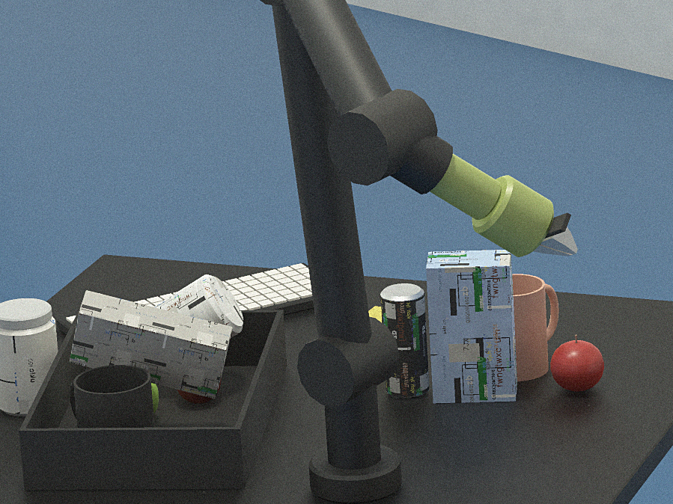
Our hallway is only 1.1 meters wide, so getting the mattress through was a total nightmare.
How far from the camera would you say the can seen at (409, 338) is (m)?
4.73
